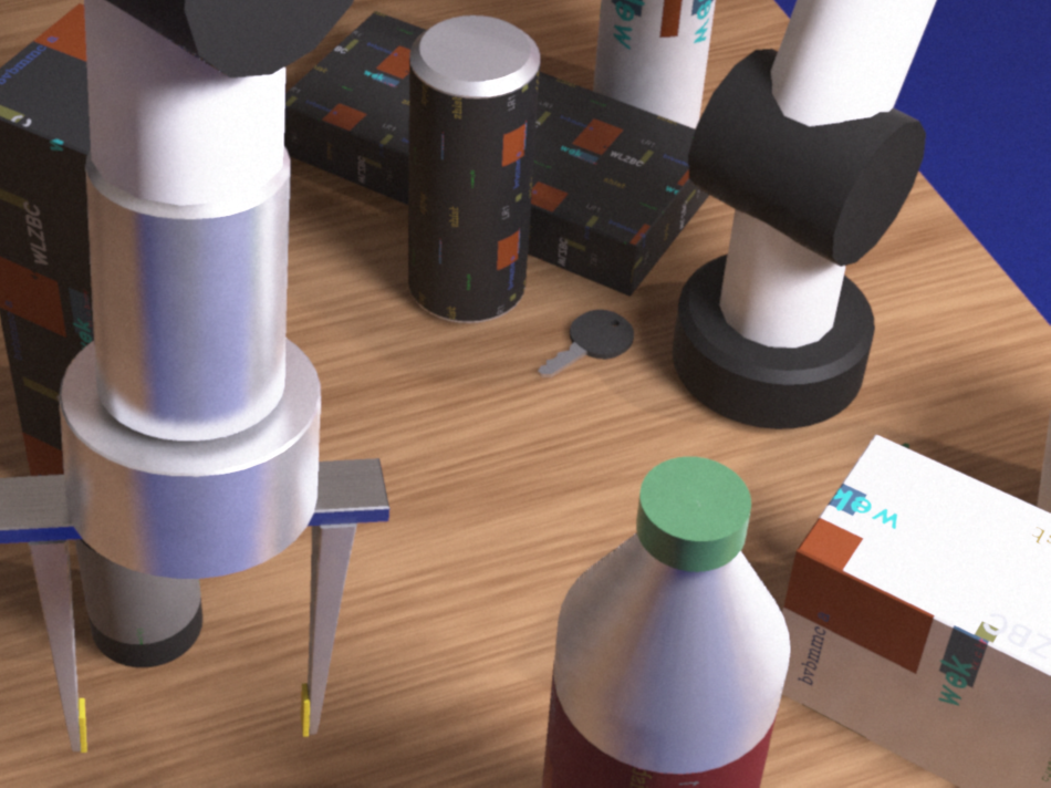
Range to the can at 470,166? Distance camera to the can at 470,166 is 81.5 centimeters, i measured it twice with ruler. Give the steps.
Distance = 81.5 cm, as given
There's nothing to calculate: the depth is 81.5 cm.
